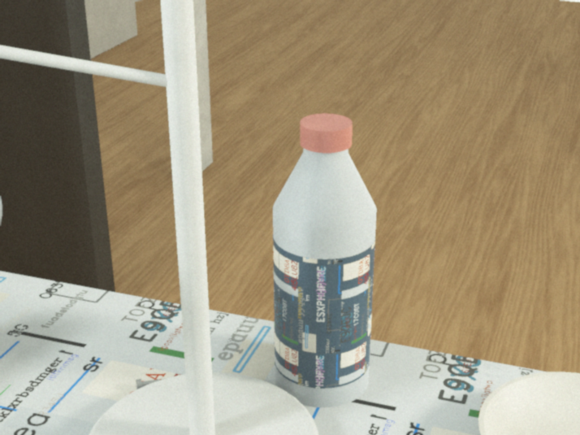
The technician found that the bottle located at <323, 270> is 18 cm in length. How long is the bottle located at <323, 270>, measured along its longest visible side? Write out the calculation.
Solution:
Physical size = 18.0 cm (your figure)
No estimate is needed, so the answer is 18.0 cm.
